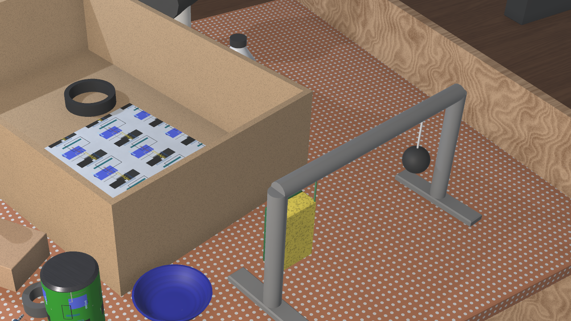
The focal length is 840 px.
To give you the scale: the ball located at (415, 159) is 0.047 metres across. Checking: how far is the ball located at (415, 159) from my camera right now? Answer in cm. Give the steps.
Physical span = 4.7 cm (your figure)
Opposite edges: (406, 169), (425, 149)
Apparent span = √((425 - 406)² + (169 - 149)²) = 28 px
Depth = focal length · physical span / apparent span = 840 · 4.7 / 28 = 141.0 cm
